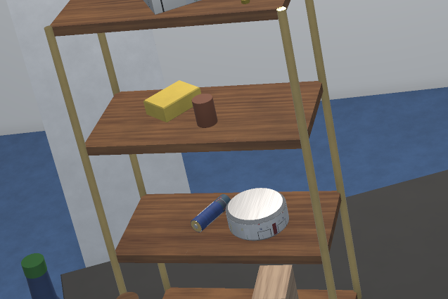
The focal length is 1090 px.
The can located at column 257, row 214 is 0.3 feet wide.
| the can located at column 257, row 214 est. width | 0.3 feet |
